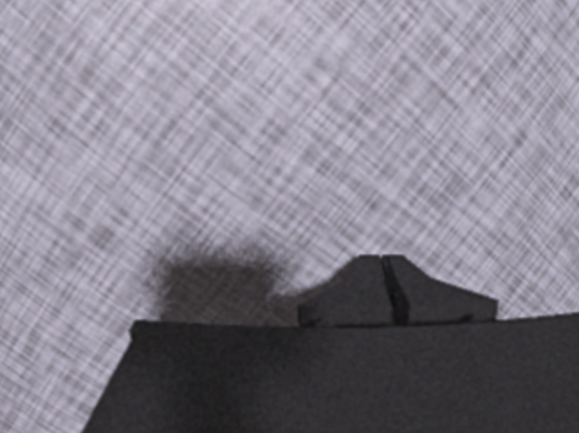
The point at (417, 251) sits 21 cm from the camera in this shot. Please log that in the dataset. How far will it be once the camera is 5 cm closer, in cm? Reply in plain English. That comes to 16 cm.
